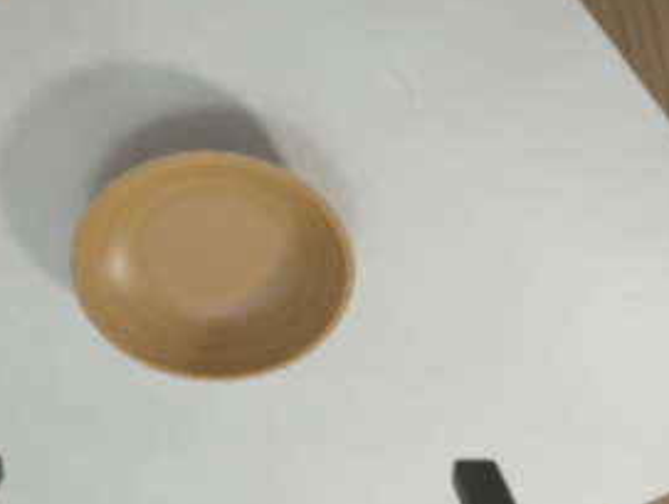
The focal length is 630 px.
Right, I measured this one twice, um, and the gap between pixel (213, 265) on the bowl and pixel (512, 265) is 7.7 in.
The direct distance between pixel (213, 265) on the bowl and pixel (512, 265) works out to 7.7 in.
